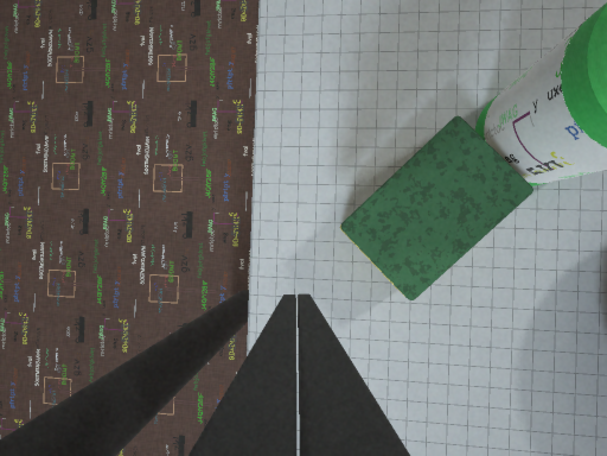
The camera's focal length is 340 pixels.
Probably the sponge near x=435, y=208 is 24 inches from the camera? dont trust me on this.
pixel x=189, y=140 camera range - 43.8 inches
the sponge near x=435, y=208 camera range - 7.2 inches
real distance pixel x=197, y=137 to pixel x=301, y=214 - 39 inches
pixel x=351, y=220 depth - 7.4 inches
